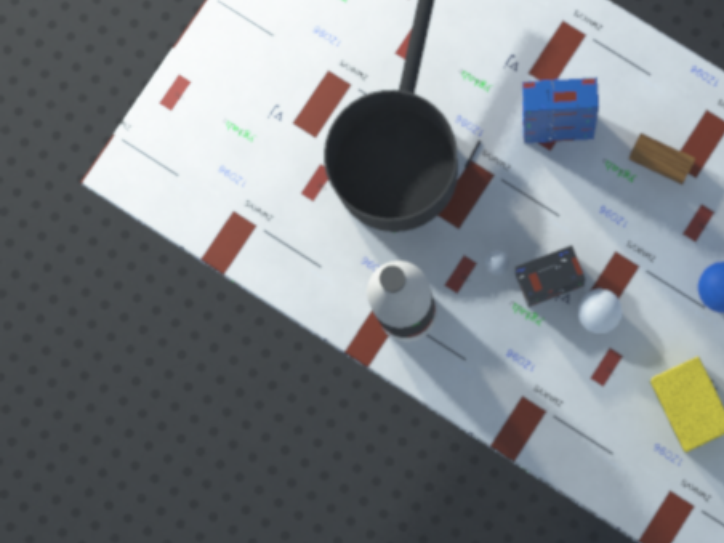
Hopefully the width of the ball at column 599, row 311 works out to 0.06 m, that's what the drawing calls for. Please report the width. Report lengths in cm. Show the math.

Distance ≈ 236.3 cm
Edge pixels: (579, 311), (620, 311)
Size in pixels = 620 - 579 = 41 px
Focal length ≈ 1860 px
Actual size = distance × size in pixels / focal length = 236.3 × 41 / 1860 = 5.2 cm
